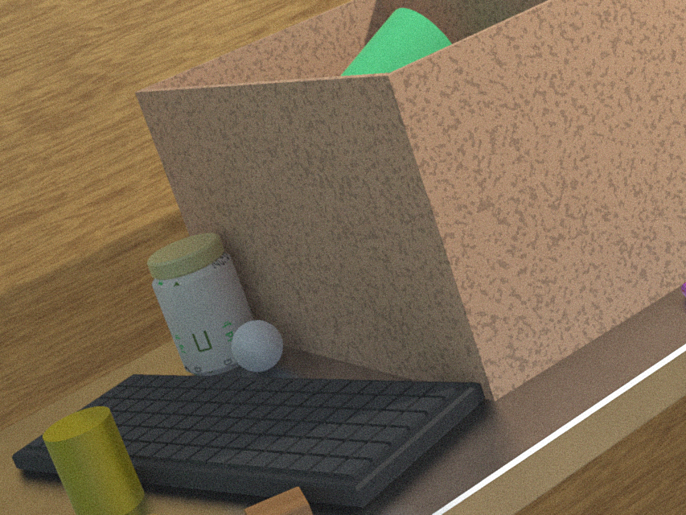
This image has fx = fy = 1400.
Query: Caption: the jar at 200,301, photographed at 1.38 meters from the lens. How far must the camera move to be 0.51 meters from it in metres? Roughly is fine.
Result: 0.87
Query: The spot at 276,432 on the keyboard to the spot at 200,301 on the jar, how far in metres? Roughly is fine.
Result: 0.26
